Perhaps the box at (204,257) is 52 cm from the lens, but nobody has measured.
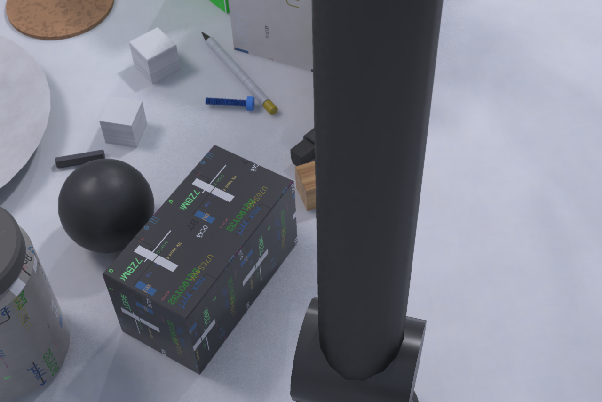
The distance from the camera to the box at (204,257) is 59.1 cm.
